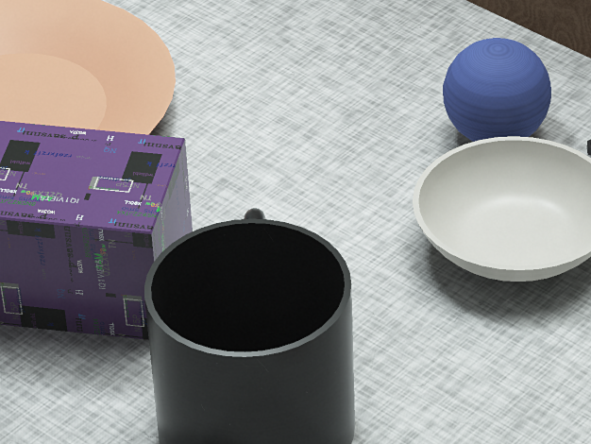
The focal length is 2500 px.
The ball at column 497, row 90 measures 5.5 centimeters across.
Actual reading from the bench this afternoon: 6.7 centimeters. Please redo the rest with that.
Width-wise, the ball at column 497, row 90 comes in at 6.7 centimeters.
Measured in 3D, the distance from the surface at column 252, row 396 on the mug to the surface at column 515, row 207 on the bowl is 29.3 centimeters.
